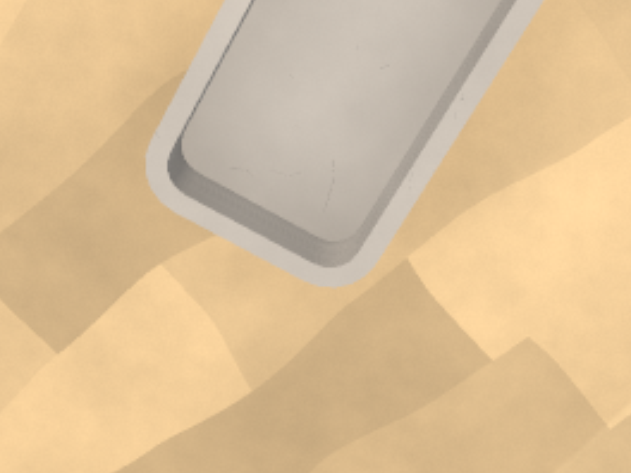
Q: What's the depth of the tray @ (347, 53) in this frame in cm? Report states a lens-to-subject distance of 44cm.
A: 44
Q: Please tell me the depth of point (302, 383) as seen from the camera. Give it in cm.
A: 51
